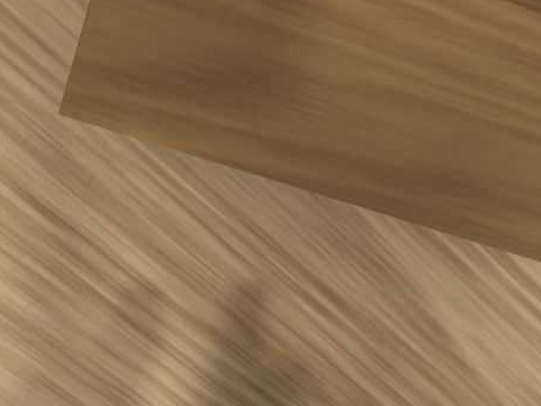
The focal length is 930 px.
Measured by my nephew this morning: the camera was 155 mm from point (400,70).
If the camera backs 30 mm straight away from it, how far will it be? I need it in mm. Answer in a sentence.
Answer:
Going by the figure you gave, it's 185 mm.
